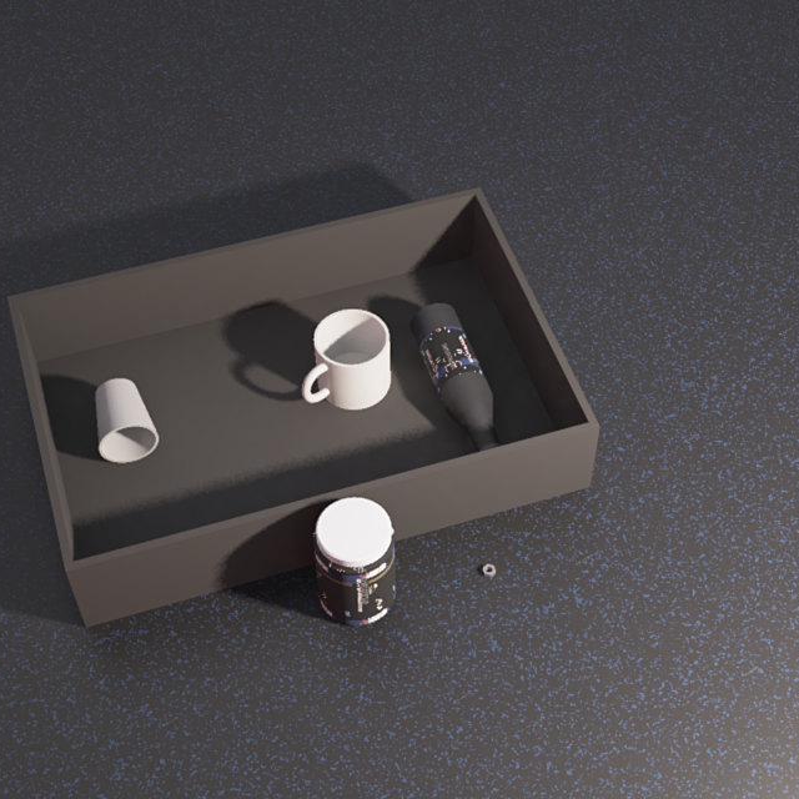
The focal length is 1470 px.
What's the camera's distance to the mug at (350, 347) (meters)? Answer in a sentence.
The distance between the lens and the mug at (350, 347) is 1.84 m.

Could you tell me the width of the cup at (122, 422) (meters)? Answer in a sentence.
Edge to edge, the cup at (122, 422) spans 0.06 m.

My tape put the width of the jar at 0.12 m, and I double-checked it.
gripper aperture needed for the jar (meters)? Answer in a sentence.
The span of the jar from edge to edge is 0.12 m.

